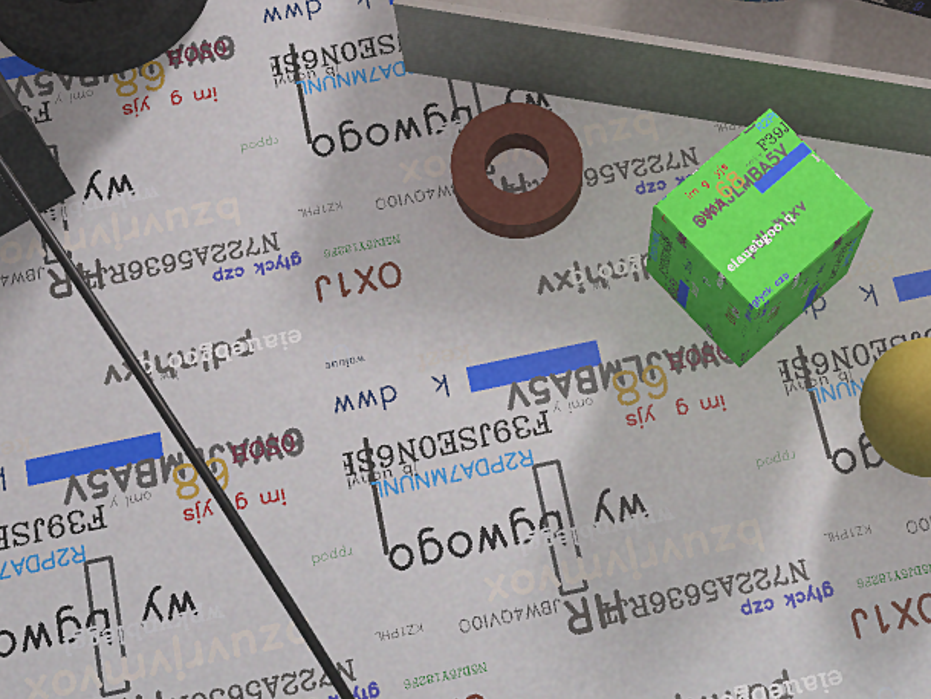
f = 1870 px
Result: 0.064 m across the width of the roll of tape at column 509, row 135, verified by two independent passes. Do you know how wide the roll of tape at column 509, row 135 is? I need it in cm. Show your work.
True size ≈ 6.4 cm (as stated)
So the width is 6.4 cm.
